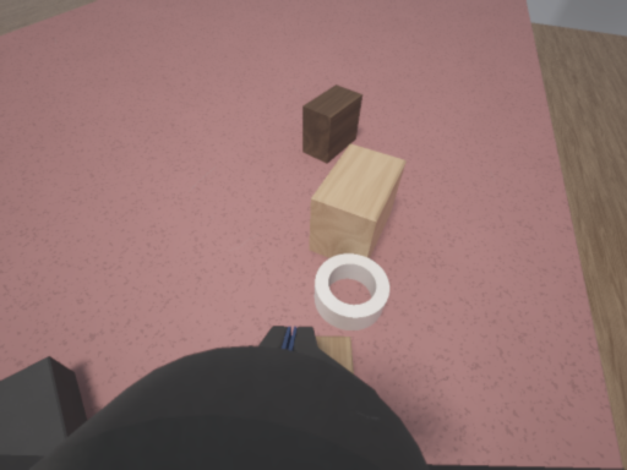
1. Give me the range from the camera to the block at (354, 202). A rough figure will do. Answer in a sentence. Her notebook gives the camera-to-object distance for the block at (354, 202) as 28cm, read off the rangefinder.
The distance from the camera to the block at (354, 202) is 28cm.
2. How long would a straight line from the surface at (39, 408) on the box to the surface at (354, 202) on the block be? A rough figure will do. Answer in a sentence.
The 3D distance between the surface at (39, 408) on the box and the surface at (354, 202) on the block comes to 26cm.
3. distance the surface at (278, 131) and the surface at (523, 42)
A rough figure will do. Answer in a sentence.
Between the surface at (278, 131) and the surface at (523, 42), the distance is 65cm.
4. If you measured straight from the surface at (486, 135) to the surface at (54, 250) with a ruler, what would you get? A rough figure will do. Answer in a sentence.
In the real scene, the surface at (486, 135) and the surface at (54, 250) are separated by 56cm, point to point.
